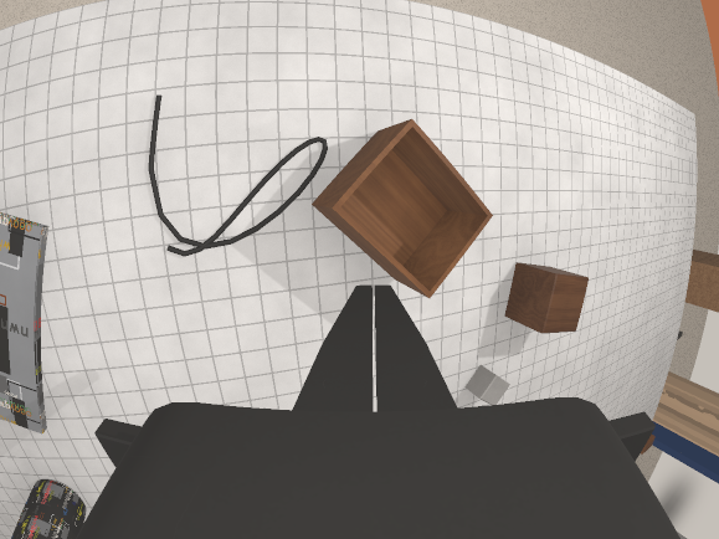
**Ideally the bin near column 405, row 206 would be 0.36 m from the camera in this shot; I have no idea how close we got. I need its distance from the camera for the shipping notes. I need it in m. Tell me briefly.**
It's 0.3 m away.

